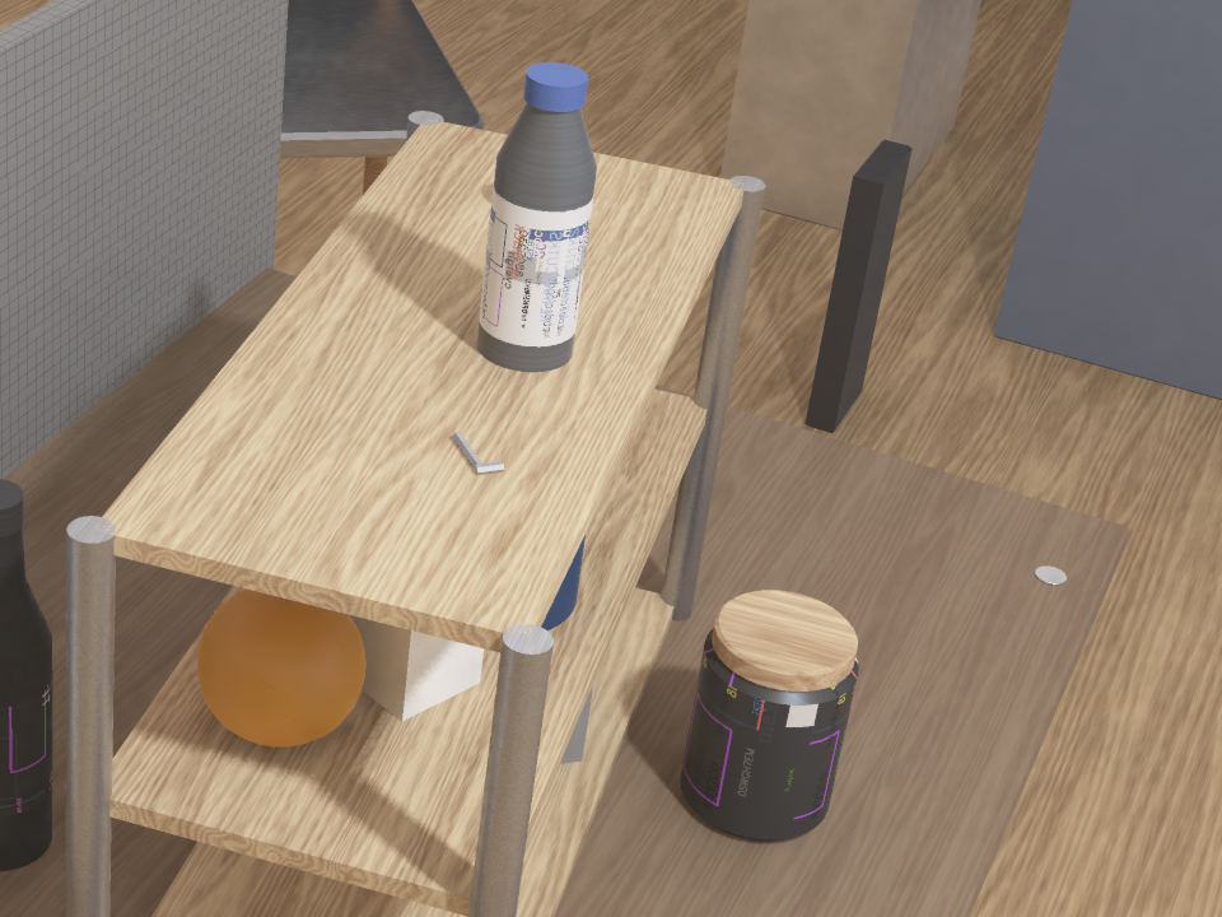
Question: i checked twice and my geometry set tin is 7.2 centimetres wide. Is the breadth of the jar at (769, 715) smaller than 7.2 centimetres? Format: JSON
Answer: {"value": false}

